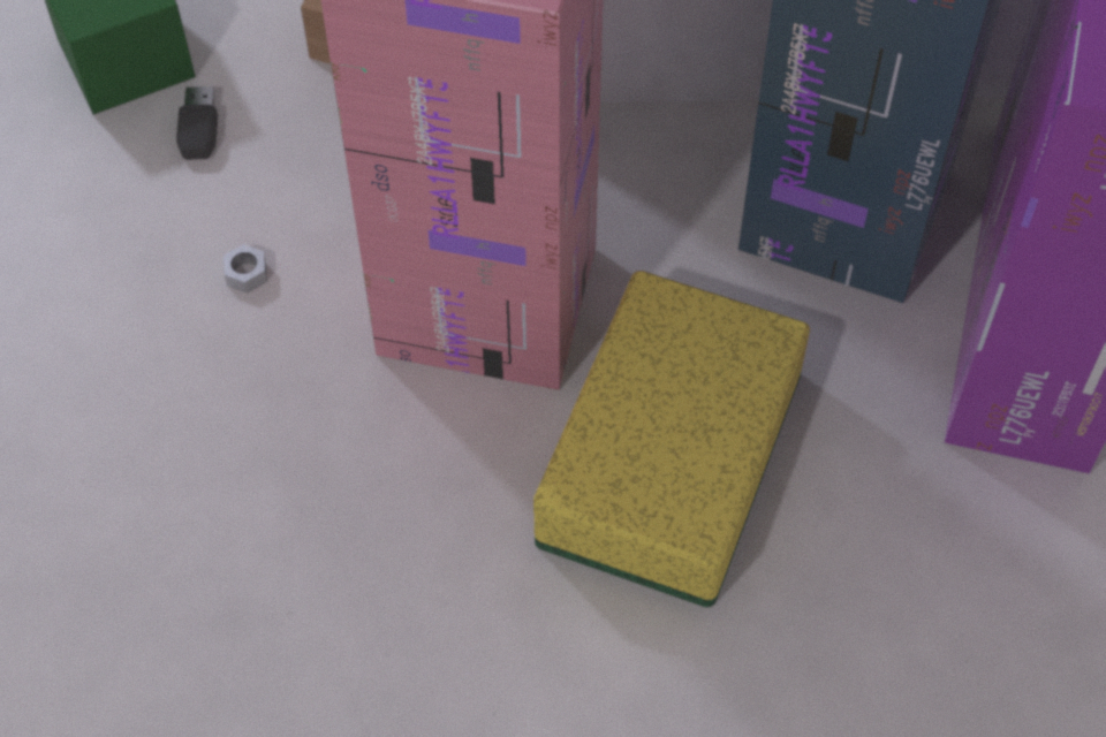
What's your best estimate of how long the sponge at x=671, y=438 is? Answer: Roughly 113 mm at its longest.
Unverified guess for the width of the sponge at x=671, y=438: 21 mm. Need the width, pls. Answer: I'd estimate 73 mm.
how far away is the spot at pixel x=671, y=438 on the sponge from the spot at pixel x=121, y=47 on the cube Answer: roughly 289 mm
